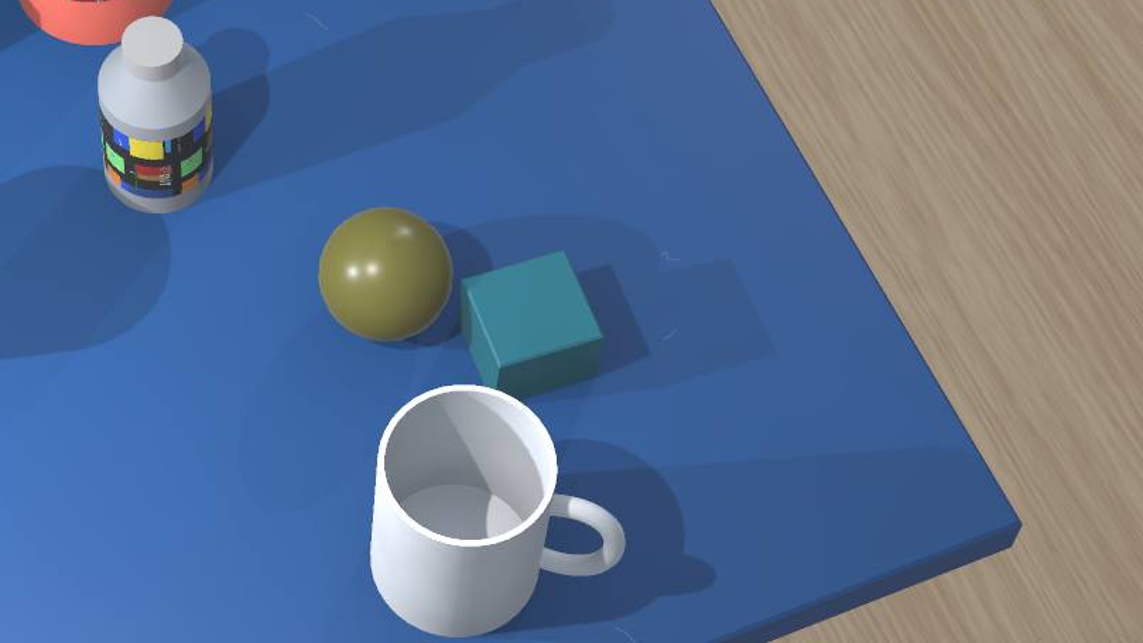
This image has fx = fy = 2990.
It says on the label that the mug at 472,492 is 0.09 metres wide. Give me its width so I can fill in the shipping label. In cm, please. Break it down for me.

Real size ~ 9.0 cm (from the question)
There's nothing to calculate: the width is 9.0 cm.
